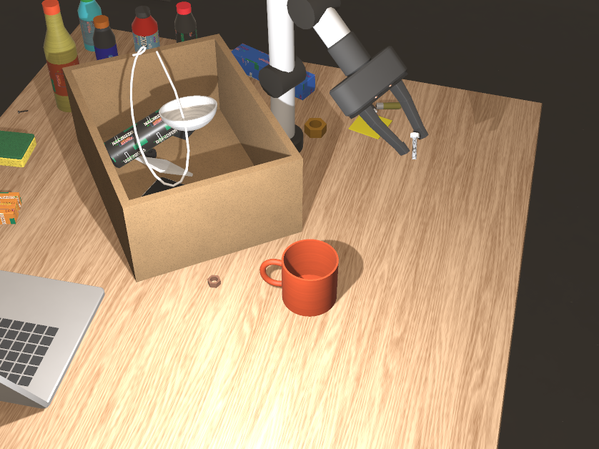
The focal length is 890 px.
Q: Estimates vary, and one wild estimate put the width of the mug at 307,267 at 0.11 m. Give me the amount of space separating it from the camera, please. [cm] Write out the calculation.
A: True size ≈ 10.8 cm
Edges: (281, 295), (338, 259)
Apparent size = √((338 - 281)² + (295 - 259)²) = 67 px
Depth = focal length × true size / apparent size = 890 × 10.8 / 67 = 143.5 cm
